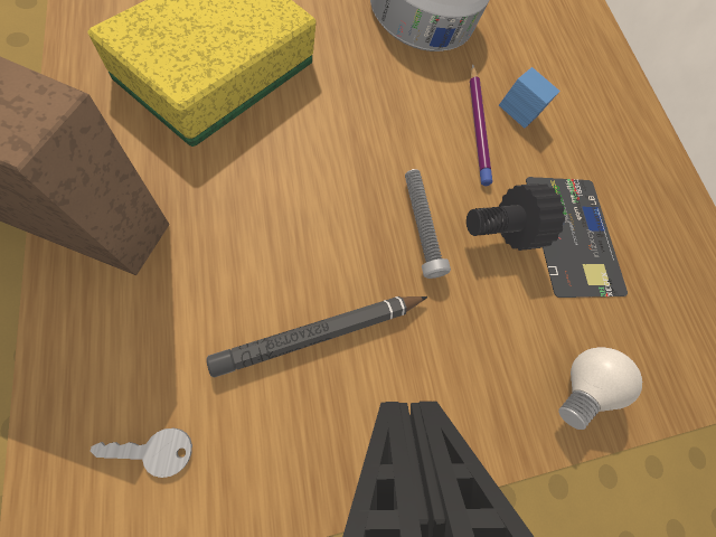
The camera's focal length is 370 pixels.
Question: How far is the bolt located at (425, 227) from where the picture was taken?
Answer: 21.5 cm

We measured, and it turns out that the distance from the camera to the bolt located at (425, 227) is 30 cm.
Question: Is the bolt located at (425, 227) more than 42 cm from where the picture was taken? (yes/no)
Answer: no

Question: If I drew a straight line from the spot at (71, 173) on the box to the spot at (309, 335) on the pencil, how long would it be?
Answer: 15.7 cm

